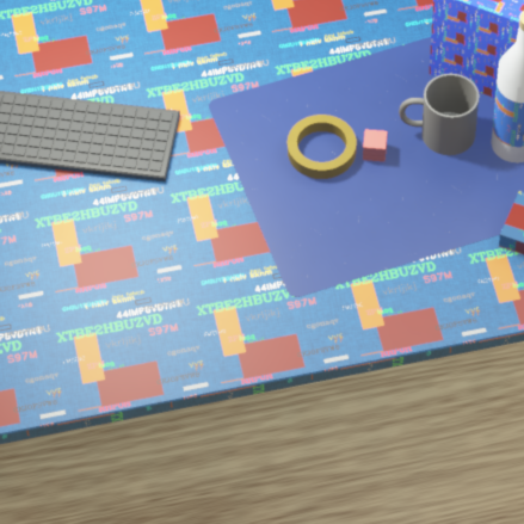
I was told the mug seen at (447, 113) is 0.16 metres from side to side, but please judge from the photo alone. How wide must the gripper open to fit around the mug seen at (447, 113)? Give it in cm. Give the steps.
Distance ≈ 346.5 cm
Endpoints: (423, 138), (474, 86)
Size in the image = √((474 - 423)² + (138 - 86)²) = 73 px
Focal length ≈ 2270 px
Physical size = distance × size in the image / focal length = 346.5 × 73 / 2270 = 11.1 cm
